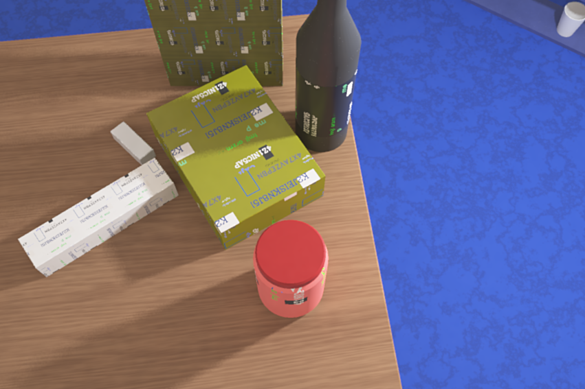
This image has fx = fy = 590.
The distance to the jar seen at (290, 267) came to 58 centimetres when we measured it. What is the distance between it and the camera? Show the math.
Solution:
Distance ≈ 58.0 cm (from the question)
No estimate is needed, so the answer is 58.0 cm.
